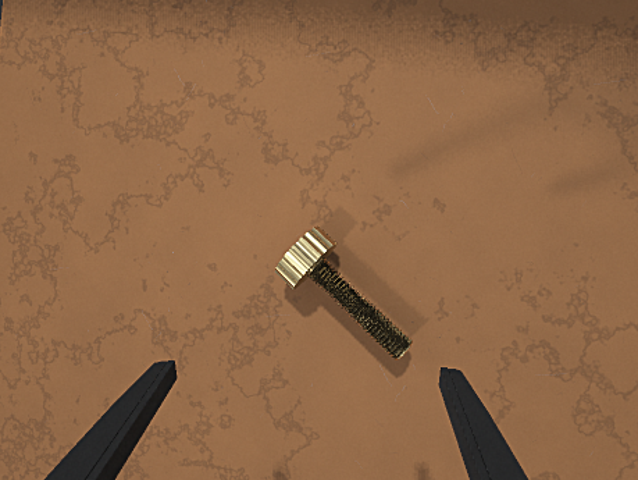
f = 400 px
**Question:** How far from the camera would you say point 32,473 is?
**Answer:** 32.3 centimeters

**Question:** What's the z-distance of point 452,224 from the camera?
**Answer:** 24 centimeters

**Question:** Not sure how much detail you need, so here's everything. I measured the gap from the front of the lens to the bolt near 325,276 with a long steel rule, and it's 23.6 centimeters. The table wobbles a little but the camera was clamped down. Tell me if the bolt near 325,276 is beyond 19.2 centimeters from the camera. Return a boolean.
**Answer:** True

